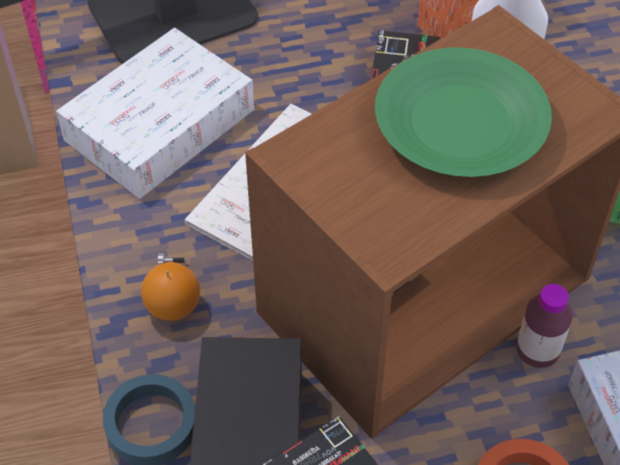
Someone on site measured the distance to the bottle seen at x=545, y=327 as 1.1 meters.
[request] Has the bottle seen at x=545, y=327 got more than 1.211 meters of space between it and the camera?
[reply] nope
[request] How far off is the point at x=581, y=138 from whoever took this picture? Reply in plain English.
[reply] The depth is 1.001 meters.
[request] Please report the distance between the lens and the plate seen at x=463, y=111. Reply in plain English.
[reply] The depth is 1.015 meters.
